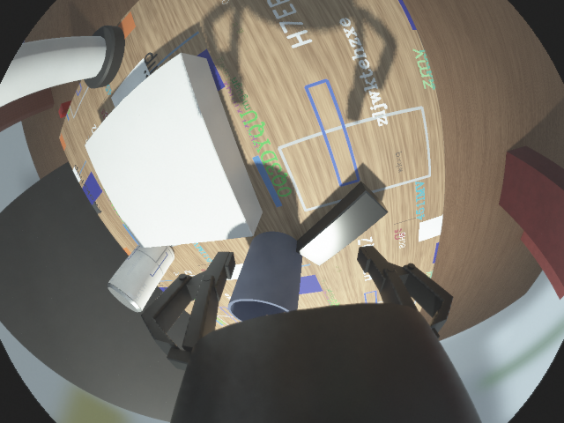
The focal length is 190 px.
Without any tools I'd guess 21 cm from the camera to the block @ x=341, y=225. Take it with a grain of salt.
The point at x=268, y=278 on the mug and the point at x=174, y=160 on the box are 13.7 cm apart.
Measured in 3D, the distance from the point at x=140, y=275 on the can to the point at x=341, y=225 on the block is 27.3 cm.
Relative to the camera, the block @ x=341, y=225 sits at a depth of 18.6 cm.
